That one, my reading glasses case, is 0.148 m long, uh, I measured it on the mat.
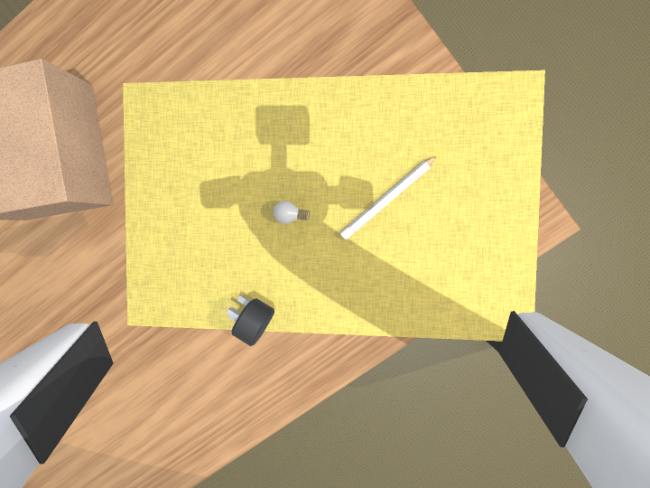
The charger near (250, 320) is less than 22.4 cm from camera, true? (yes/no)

no

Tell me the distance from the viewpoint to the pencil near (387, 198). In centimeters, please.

36.5

